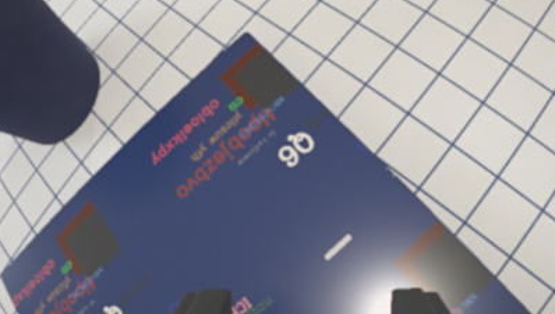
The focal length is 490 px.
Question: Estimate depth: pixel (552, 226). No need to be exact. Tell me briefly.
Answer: Depth: 6 in.

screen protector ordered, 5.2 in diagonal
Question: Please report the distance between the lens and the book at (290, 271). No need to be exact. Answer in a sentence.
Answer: The camera is 6 in from the book at (290, 271).

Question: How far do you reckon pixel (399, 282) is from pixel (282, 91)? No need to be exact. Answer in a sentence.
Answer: The distance is about 3 in.

